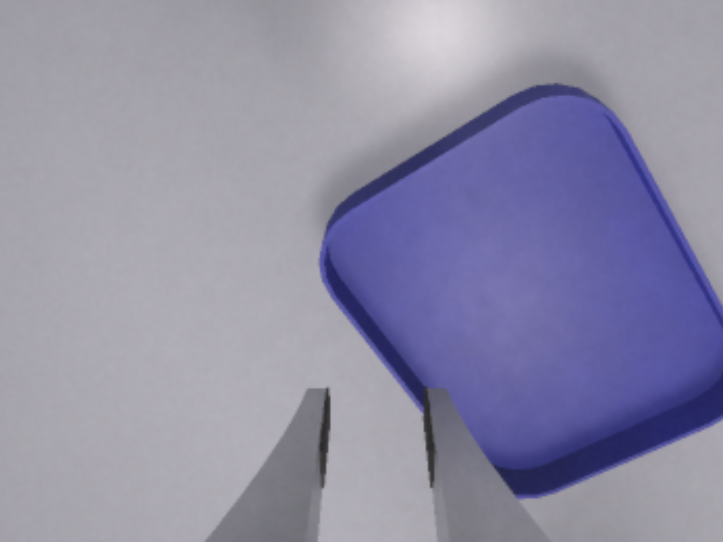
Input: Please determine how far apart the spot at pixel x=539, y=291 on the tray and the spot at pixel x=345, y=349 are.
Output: Approx. 0.089 meters
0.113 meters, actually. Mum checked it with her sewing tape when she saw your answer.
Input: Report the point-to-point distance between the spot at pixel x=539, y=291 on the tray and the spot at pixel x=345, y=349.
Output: 0.113 meters
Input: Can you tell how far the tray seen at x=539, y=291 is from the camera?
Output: Approx. 0.344 meters
